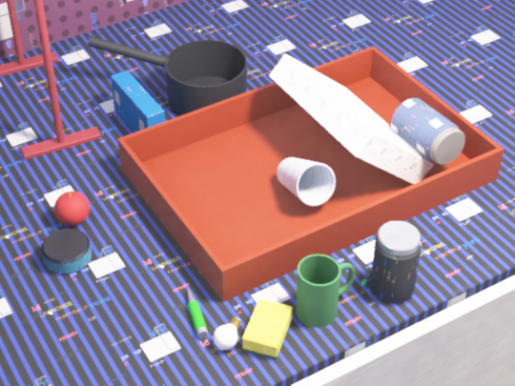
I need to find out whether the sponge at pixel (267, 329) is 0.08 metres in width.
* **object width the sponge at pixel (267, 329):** 0.06 metres.
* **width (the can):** 0.08 metres.
